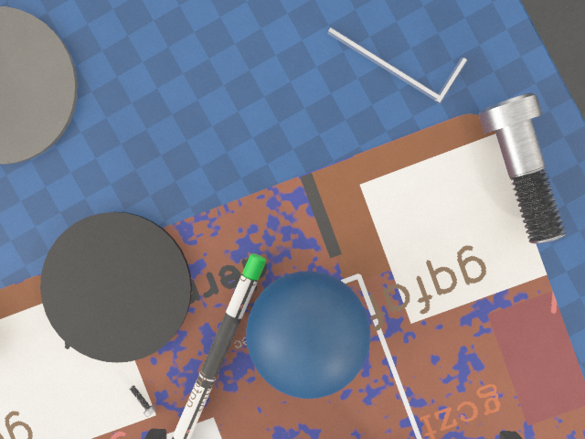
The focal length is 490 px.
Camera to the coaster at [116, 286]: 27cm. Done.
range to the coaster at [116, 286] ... 27cm.
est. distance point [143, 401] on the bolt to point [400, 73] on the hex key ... 23cm.
